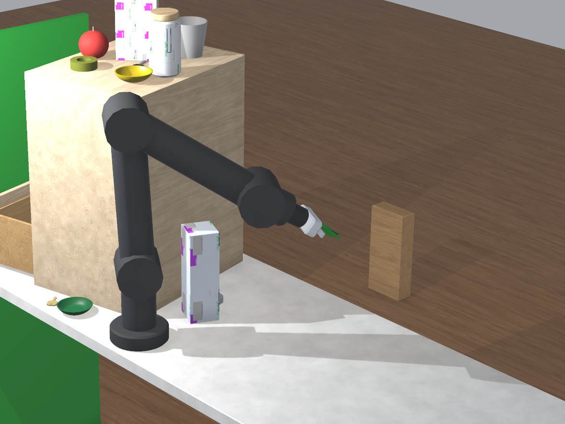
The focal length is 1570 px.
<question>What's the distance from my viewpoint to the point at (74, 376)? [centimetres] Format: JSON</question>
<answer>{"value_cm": 439}</answer>
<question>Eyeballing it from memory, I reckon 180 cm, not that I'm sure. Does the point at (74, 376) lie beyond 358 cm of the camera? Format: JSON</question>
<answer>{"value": true}</answer>
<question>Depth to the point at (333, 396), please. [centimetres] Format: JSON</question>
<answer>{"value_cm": 316}</answer>
